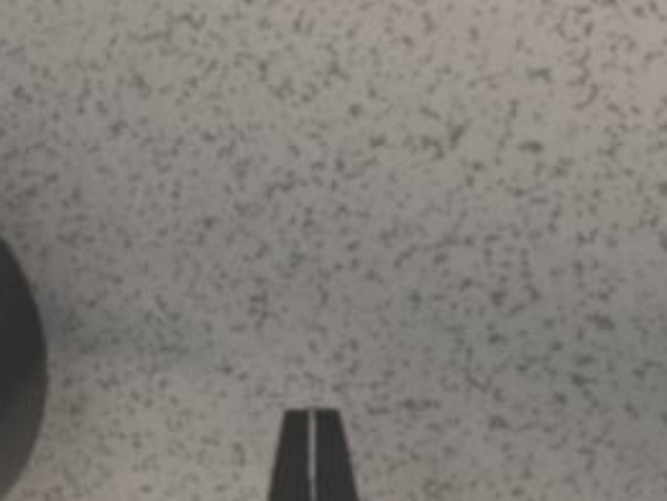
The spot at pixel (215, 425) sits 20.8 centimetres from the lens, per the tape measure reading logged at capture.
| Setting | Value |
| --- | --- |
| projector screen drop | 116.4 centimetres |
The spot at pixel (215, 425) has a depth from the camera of 20.8 centimetres.
